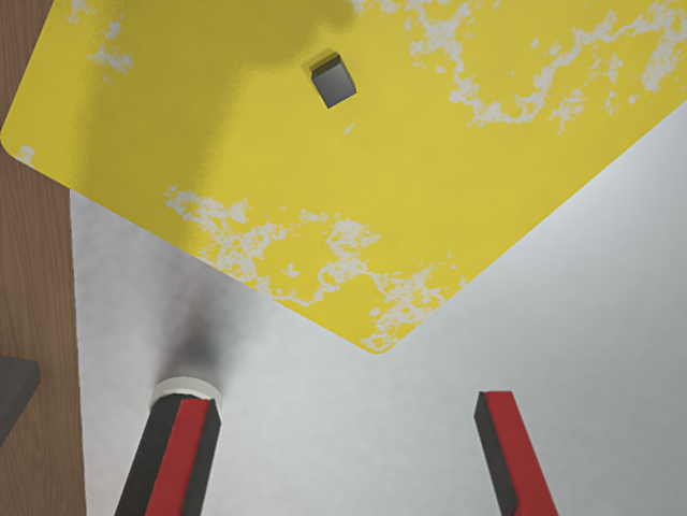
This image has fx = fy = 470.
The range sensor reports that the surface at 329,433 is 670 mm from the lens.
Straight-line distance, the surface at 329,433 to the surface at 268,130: 446 mm.
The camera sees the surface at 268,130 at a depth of 409 mm.
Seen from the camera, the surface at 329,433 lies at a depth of 670 mm.
